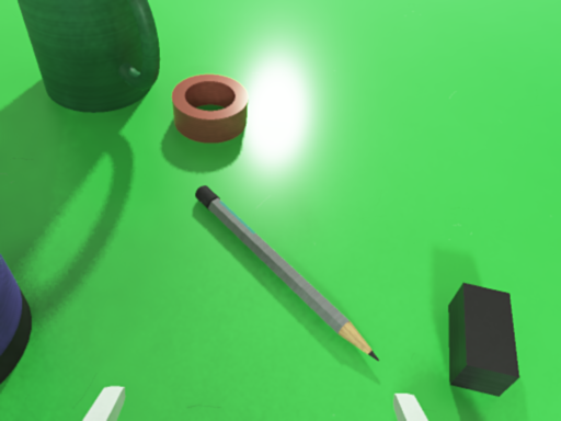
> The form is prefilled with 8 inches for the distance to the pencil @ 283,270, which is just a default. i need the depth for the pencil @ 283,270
10 inches
